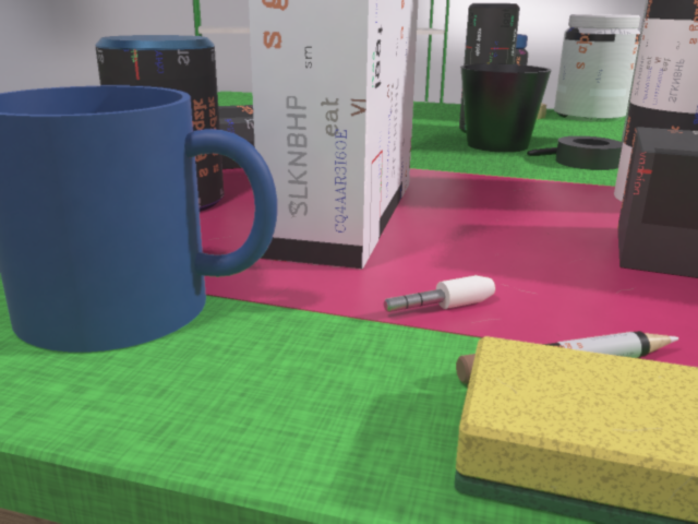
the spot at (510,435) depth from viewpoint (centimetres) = 17.8
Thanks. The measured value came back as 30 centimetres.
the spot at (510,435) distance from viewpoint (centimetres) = 30
